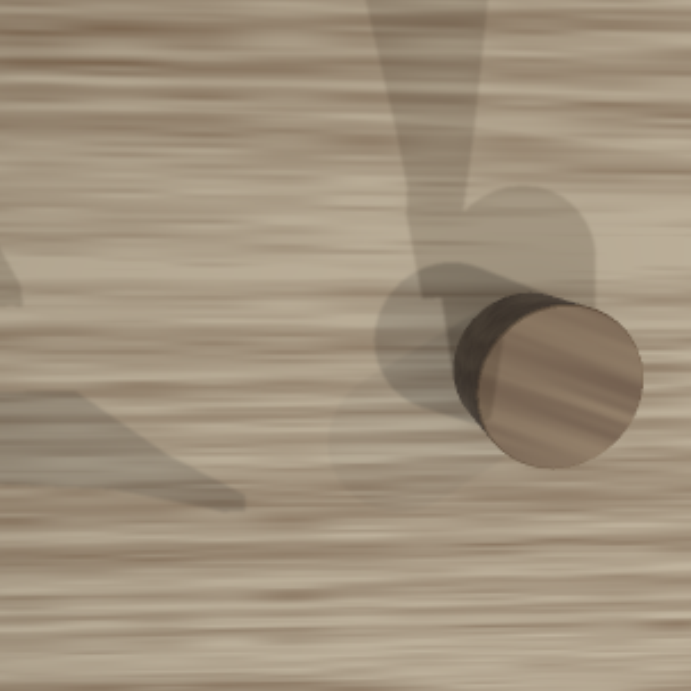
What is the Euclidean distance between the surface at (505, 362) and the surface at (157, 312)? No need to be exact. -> Approx. 9 cm.
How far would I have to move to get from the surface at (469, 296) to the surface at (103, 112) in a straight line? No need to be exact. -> Approx. 10 cm.
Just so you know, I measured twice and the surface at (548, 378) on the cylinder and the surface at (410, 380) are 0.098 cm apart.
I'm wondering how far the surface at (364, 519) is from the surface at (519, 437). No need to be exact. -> Approx. 6 cm.
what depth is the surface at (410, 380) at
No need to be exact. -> Approx. 19 cm.
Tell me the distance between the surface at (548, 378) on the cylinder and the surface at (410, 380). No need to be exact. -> It looks closer to 4 cm, so I'd double-check that 0.098 cm.
